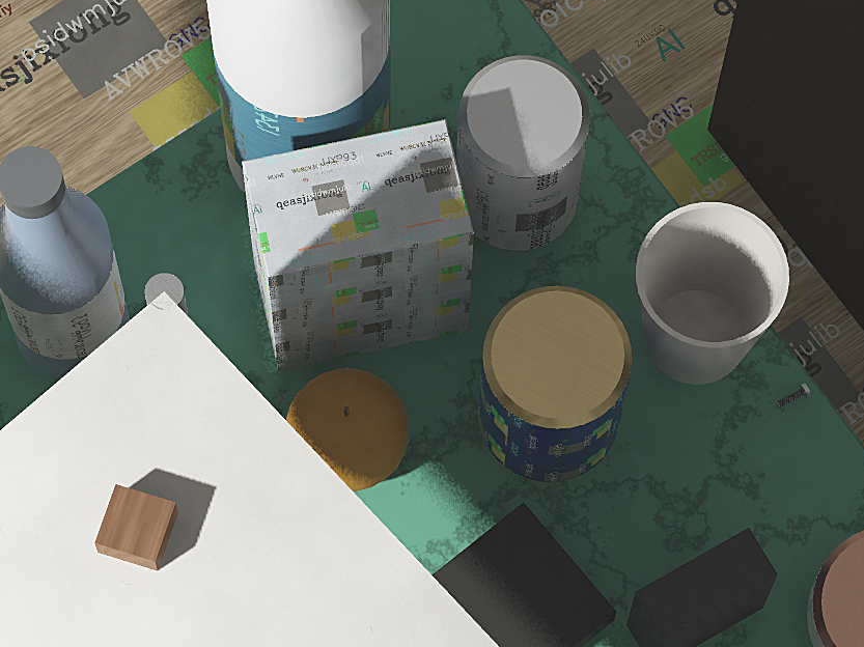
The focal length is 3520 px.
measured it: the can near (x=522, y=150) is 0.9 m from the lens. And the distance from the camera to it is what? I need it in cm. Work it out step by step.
Depth ≈ 90.0 cm (given)
There's nothing to calculate: the depth is 90.0 cm.
